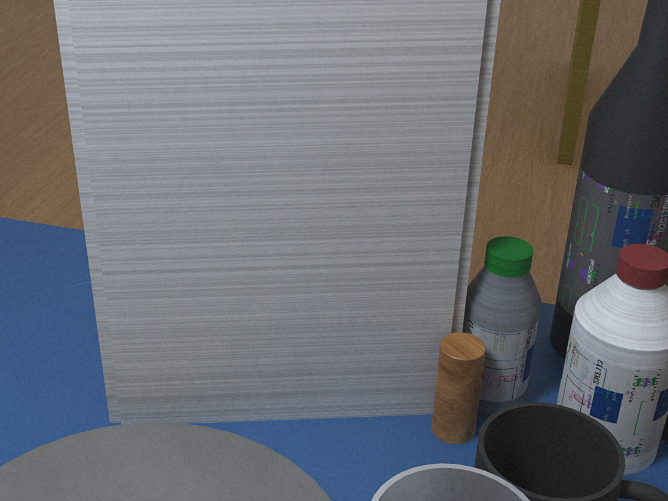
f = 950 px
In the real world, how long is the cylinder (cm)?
I'd put the cylinder at 7.8 centimeters.
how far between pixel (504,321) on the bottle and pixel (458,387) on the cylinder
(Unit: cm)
Roughly 5.3 centimeters in a straight line.
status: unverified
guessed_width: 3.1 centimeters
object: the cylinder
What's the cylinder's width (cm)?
Approximately 2.9 centimeters.
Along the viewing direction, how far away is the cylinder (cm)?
Its depth is about 61.6 centimeters.
